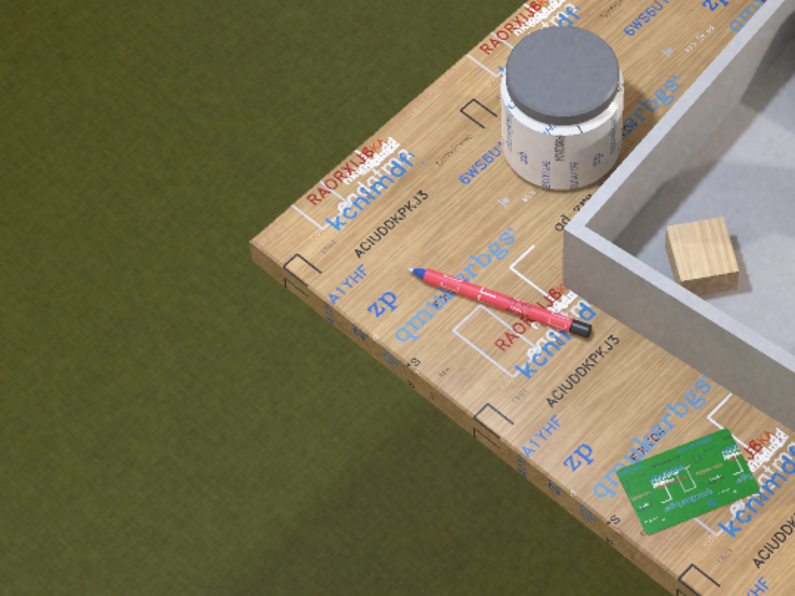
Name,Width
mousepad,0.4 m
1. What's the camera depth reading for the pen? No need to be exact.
Approximately 1.9 m
